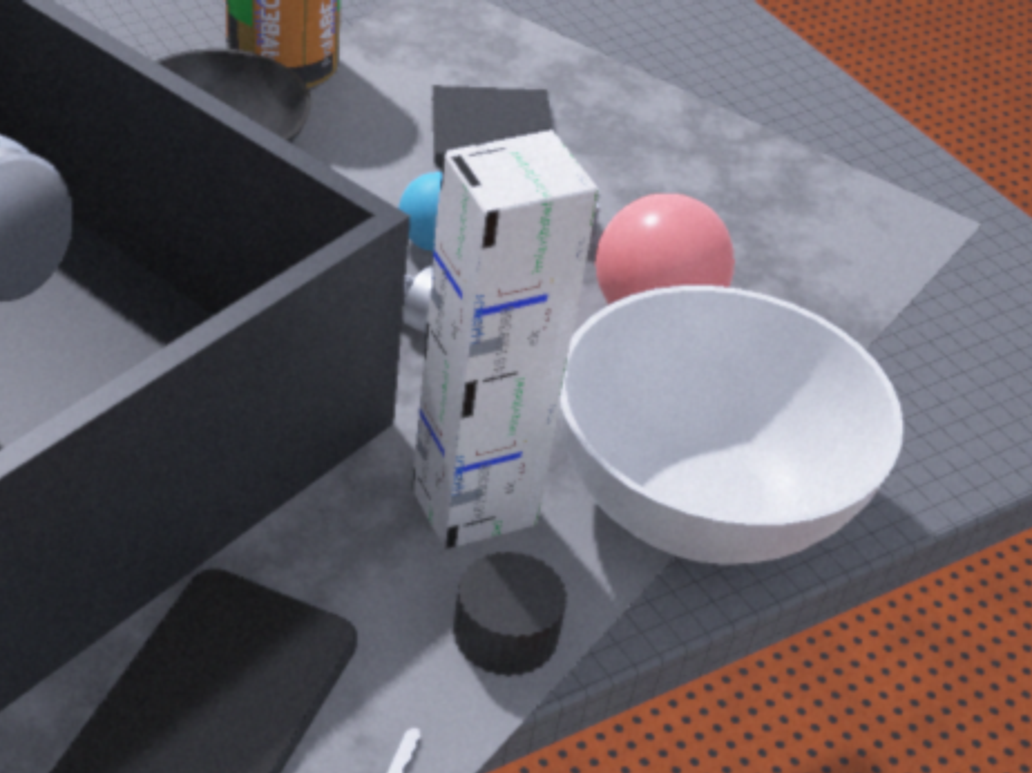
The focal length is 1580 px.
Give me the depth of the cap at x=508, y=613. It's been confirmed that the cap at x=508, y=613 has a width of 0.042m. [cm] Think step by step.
Real span = 4.2 cm (given)
Edges: (457, 606), (561, 621)
Span in the image = √((561 − 457)² + (621 − 606)²) = 105 px
Distance from the camera = focal length × real span ÷ span in the image = 1580 × 4.2 ÷ 105 = 63.2 cm
